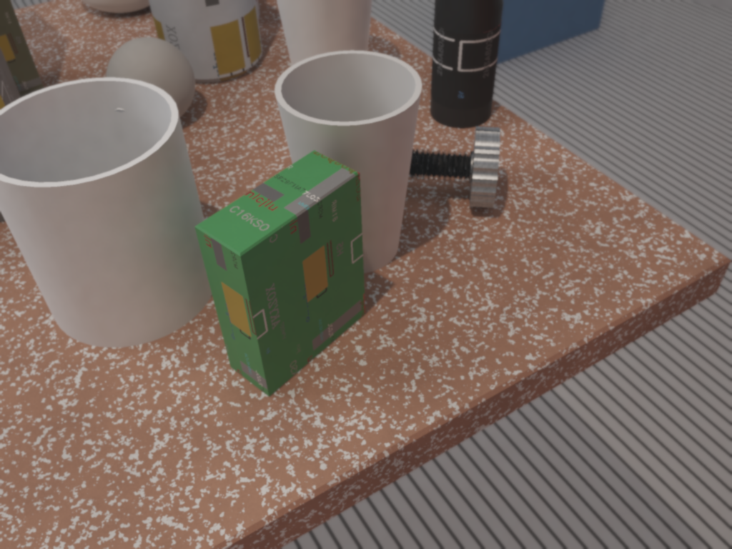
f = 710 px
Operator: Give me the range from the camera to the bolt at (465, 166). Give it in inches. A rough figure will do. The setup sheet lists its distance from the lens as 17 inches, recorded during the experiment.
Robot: 17
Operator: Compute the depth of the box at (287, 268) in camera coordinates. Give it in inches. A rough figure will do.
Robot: 12
